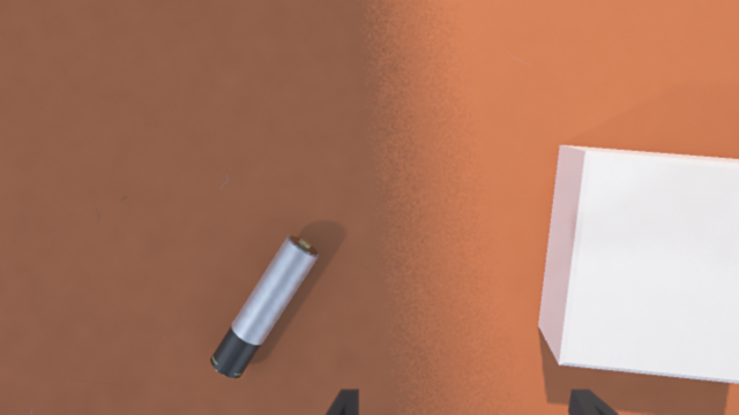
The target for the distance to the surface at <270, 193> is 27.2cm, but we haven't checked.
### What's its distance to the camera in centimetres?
19

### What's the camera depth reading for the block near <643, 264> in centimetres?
15.1

